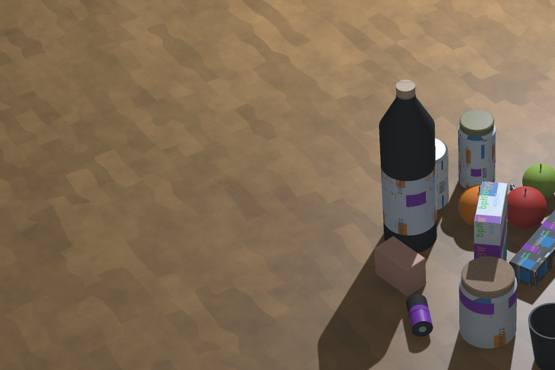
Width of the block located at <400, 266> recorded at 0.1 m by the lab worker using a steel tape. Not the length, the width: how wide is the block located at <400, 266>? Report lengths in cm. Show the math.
Real size = 10.0 cm (from the question)
There's nothing to calculate: the width is 10.0 cm.
